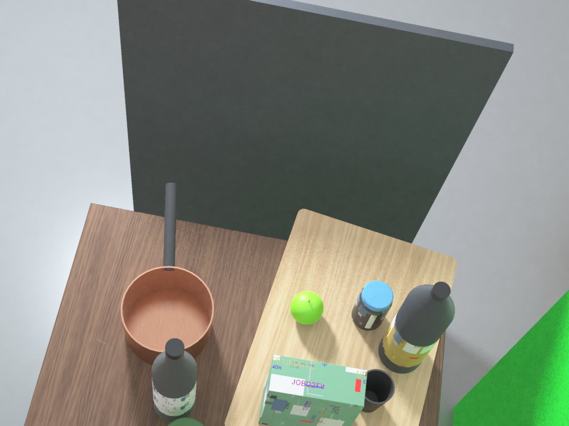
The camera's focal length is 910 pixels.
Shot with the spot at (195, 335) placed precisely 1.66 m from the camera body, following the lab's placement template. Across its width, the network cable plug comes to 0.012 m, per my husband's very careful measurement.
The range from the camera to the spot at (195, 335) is 1.66 m.
